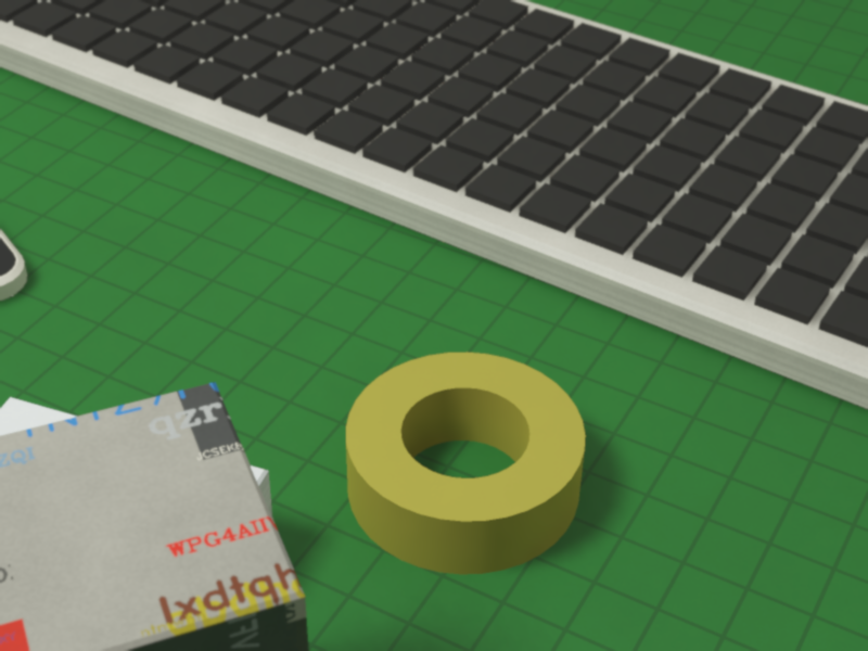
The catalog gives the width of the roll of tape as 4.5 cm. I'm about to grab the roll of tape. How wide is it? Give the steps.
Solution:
Actual size ≈ 4.5 cm (from the question)
So the width is 4.5 cm.
